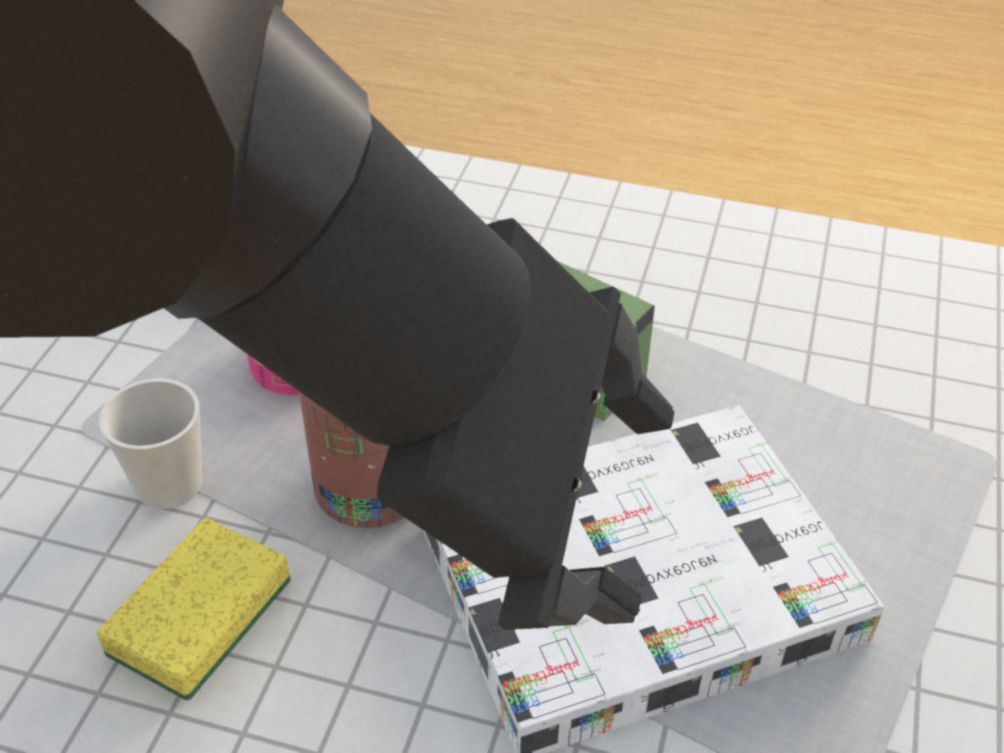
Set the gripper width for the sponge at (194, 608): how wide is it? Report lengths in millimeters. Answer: Maybe 78 millimetres.
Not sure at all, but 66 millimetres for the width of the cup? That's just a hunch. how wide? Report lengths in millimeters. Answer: roughly 64 millimetres
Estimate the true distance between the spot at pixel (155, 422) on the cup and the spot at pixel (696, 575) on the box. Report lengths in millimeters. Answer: It comes to 416 millimetres.
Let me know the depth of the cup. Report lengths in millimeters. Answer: Roughly 926 millimetres from the viewpoint.
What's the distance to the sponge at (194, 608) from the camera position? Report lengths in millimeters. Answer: Estimated at 824 millimetres.
